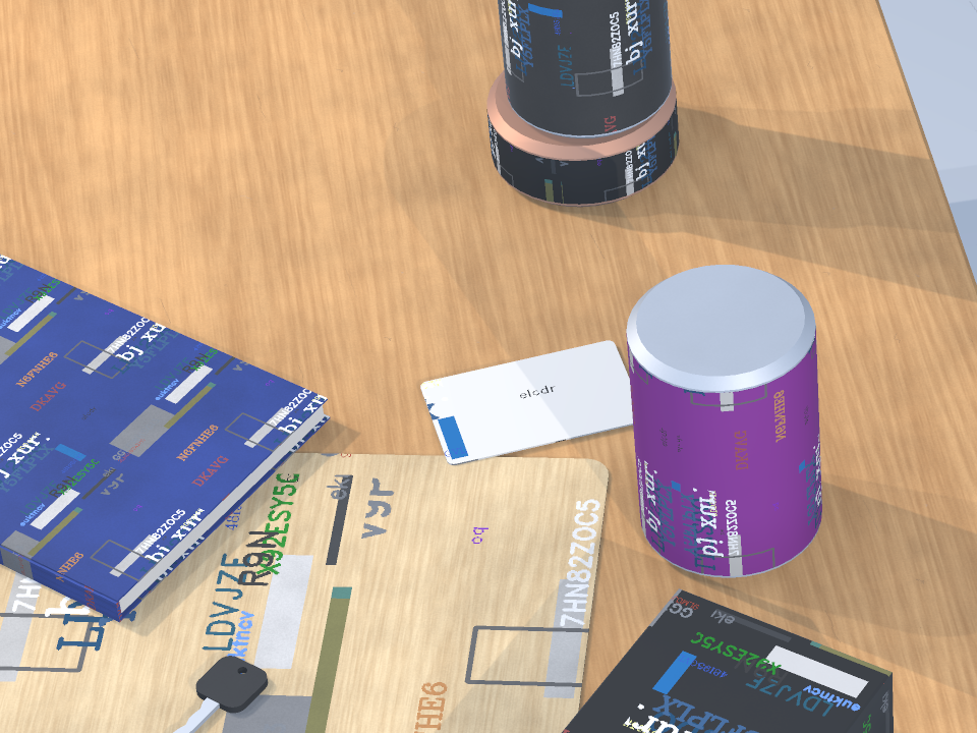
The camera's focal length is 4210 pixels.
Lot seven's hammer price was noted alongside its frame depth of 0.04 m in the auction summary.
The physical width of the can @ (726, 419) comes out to 0.07 m.
